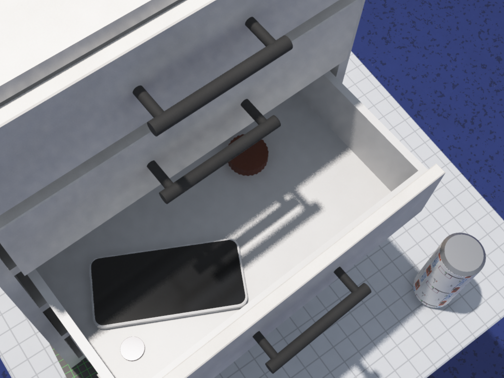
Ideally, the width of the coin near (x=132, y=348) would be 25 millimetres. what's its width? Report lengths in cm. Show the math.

Depth ≈ 65.0 cm
Edge pixels: (120, 348), (144, 348)
Size in the image = 144 − 120 = 24 px
Focal length ≈ 720 px
Actual size = depth × size in the image / focal length = 65.0 × 24 / 720 = 2.2 cm
